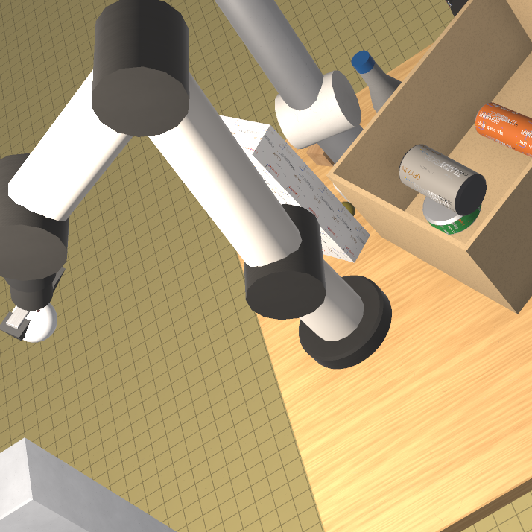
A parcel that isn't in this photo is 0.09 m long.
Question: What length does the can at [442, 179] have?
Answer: around 0.13 m

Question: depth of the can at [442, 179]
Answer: around 1.85 m

